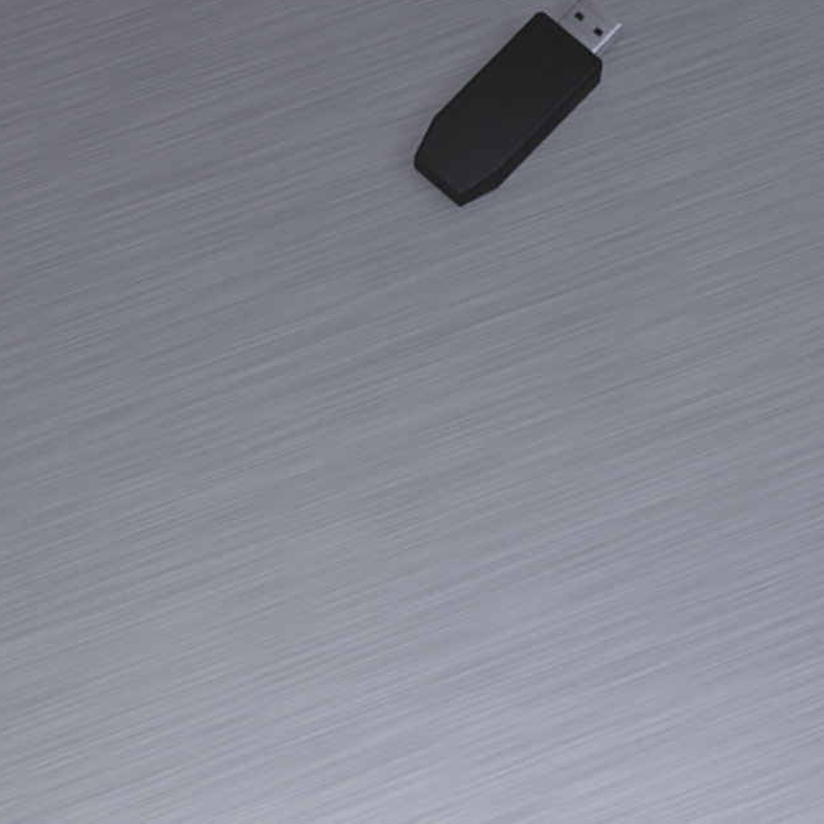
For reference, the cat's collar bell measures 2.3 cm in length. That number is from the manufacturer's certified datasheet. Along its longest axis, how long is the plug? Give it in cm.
Probably 3.7 cm.

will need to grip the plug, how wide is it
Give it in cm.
1.4 cm or so.

